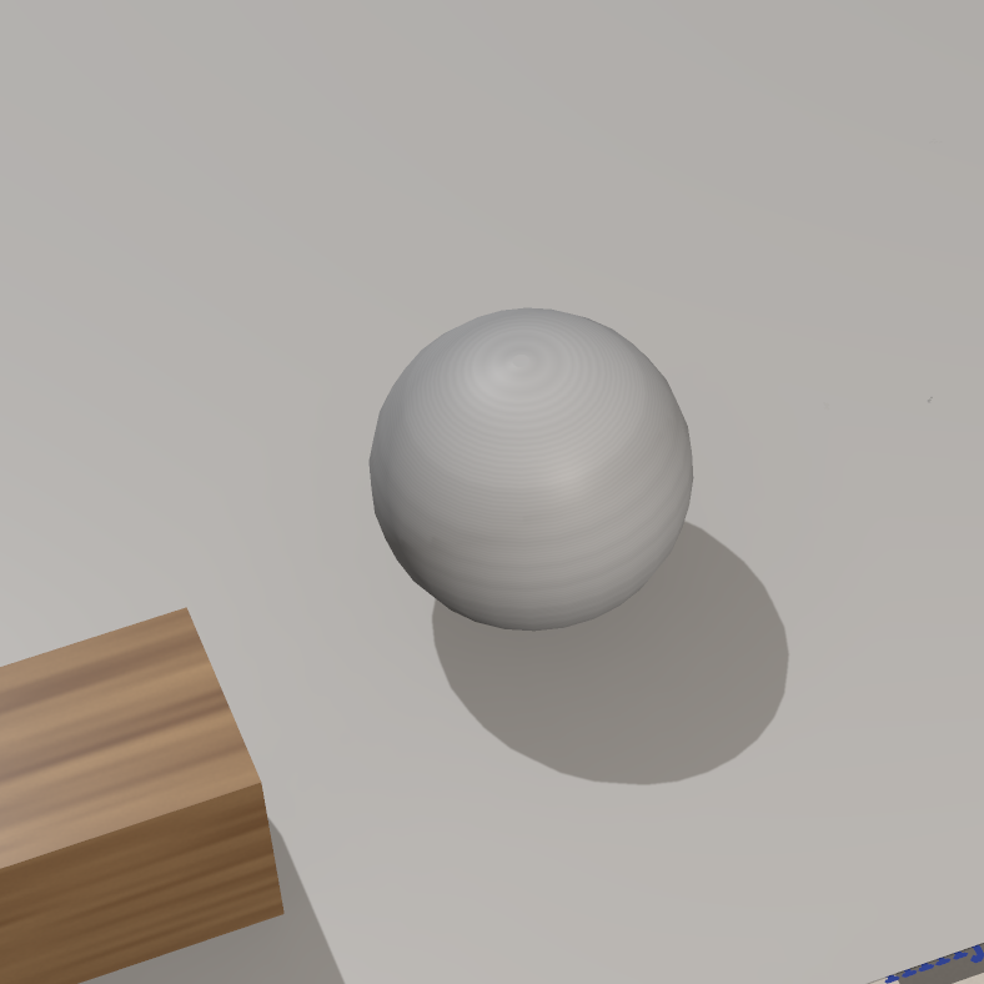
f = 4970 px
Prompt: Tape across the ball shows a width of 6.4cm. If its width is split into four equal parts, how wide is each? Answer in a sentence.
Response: Going by the figure you gave, it's 1.6cm.

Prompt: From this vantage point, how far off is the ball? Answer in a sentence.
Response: In camera coordinates, the ball has a depth of 96.9cm.

